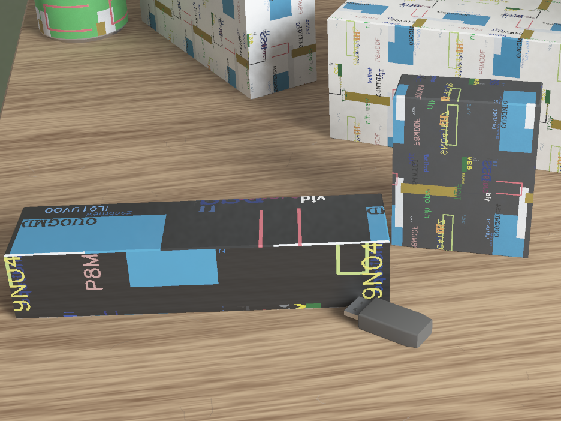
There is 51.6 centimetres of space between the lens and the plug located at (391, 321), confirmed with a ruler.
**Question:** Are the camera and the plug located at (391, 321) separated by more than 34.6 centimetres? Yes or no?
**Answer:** Yes.

